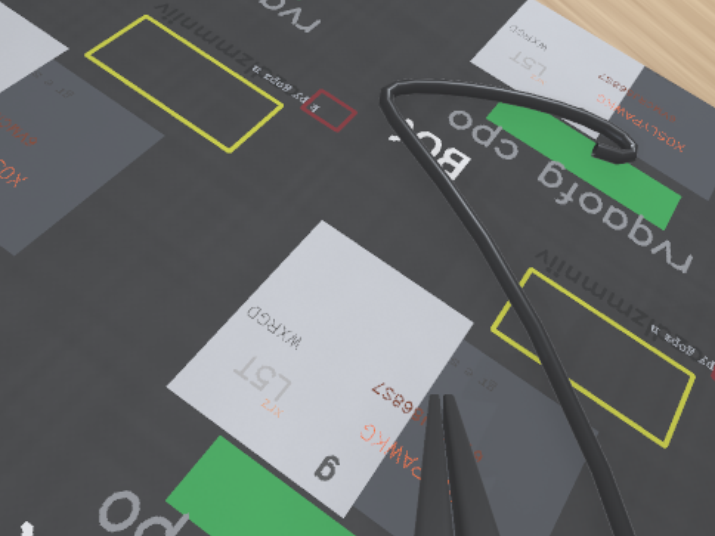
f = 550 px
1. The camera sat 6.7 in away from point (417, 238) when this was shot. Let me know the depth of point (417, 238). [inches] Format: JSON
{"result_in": 6.7}
